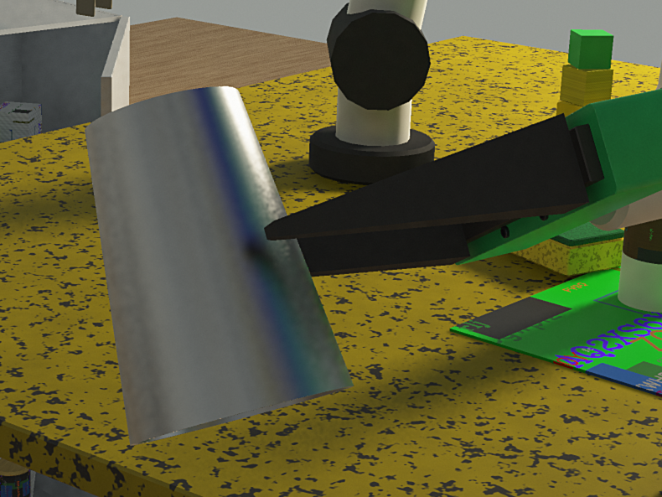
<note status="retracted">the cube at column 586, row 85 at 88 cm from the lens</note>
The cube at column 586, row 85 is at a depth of 179 cm.
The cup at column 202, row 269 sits 58.9 cm from the camera.
